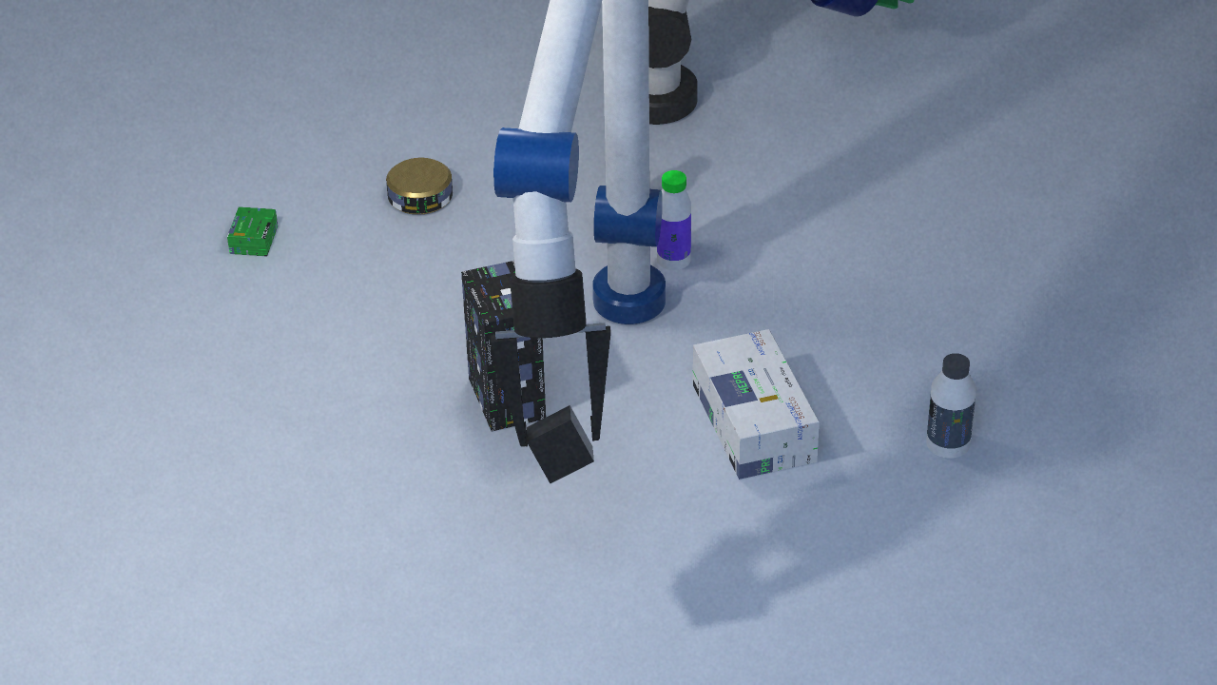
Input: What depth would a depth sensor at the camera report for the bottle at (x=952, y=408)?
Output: About 2.78 metres.
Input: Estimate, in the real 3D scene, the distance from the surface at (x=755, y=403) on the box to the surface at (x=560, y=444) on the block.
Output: About 0.39 metres.
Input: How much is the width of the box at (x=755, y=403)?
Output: About 0.11 metres.
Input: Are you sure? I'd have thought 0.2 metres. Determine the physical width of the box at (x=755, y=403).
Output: About 0.11 metres.
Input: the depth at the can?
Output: About 3.18 metres.
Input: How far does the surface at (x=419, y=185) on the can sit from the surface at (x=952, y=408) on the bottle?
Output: About 0.8 metres.
